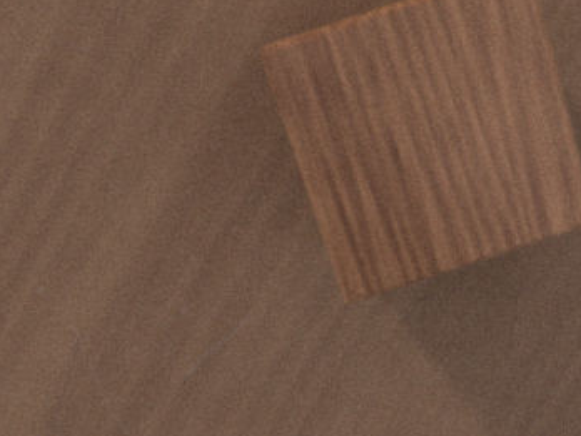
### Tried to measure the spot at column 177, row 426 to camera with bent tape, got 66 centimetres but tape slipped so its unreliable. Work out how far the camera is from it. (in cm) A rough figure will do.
23 centimetres.

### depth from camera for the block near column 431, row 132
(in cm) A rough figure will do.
16 centimetres.

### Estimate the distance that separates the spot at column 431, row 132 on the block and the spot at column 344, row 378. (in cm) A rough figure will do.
9 centimetres.

